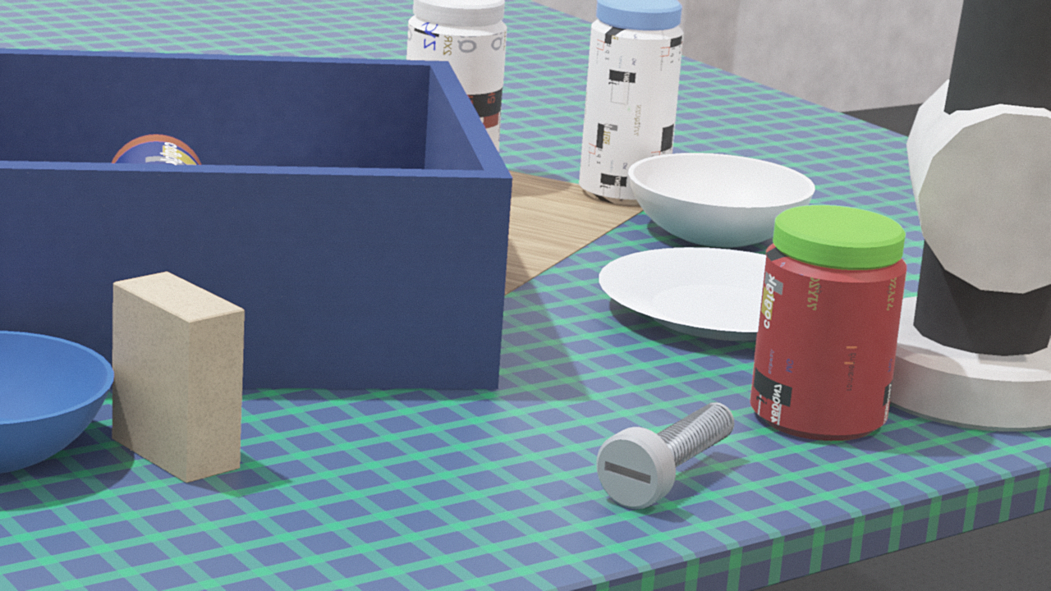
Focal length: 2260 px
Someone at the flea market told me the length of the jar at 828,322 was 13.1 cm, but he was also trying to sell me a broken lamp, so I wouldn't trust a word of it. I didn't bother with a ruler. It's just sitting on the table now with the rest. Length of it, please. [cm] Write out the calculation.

Depth ≈ 120.2 cm
Edge pixels: (814, 439), (843, 207)
Apparent size = √((843 - 814)² + (439 - 207)²) = 234 px
Physical size = depth · apparent size / focal length = 120.2 · 234 / 2260 = 12.4 cm
